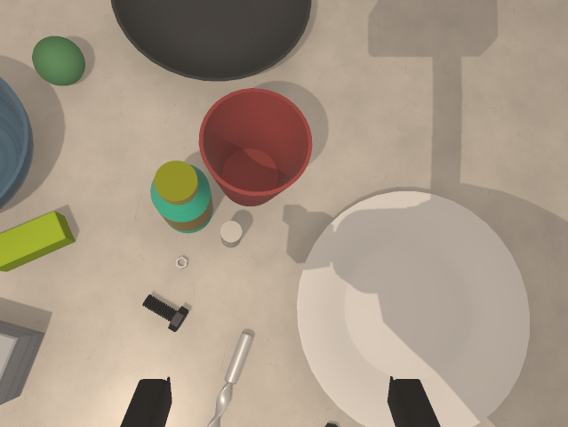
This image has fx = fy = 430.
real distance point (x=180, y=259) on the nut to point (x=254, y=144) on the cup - 127 millimetres
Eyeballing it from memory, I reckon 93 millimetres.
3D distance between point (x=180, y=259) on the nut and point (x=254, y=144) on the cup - 127 millimetres
